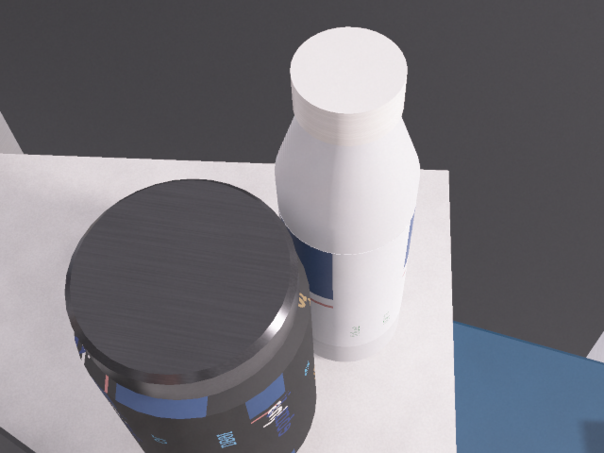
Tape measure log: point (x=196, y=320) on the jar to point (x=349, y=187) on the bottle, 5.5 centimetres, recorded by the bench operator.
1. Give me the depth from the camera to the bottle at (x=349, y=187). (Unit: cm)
21.9 centimetres
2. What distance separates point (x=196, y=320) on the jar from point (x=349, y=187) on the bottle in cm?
5.5 centimetres
